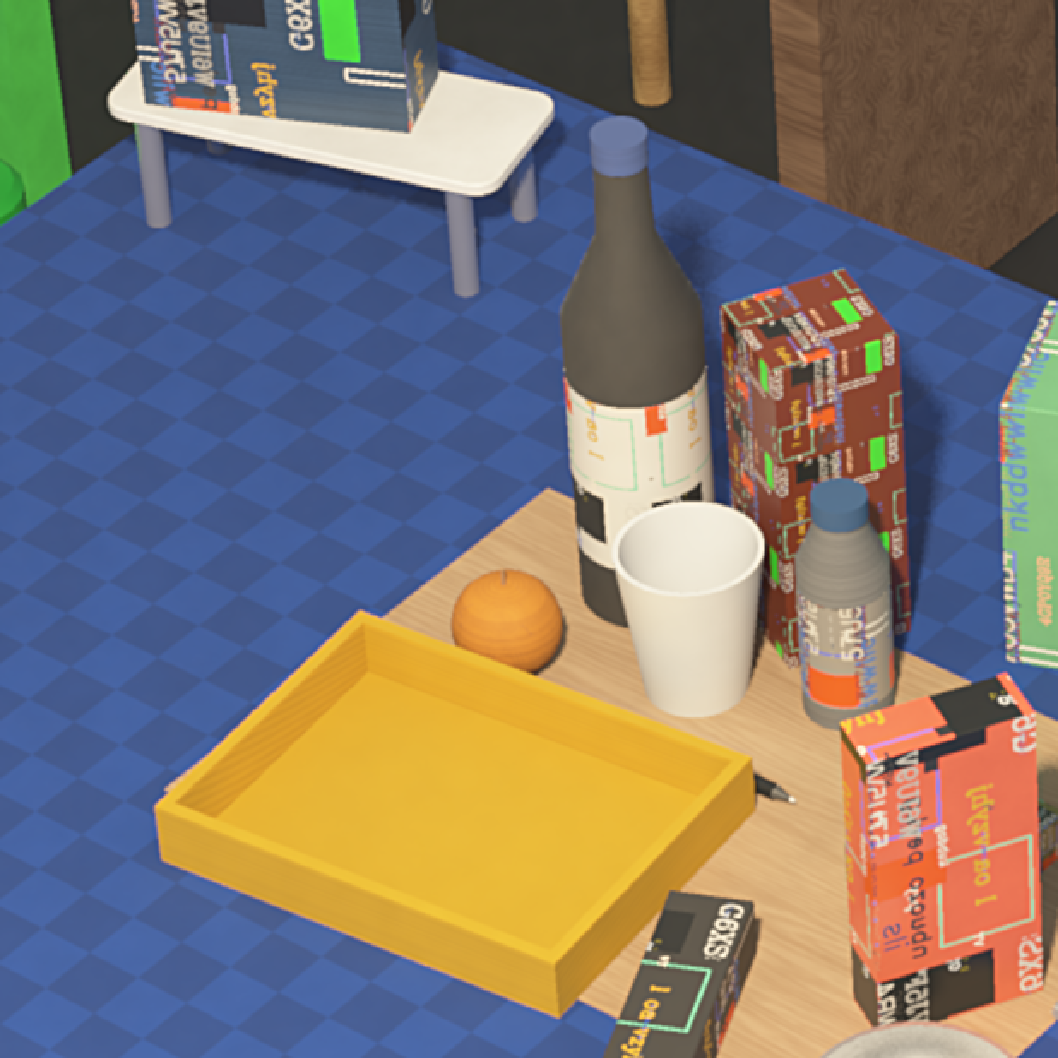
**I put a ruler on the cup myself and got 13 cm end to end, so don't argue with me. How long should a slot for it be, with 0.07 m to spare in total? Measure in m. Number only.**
0.2

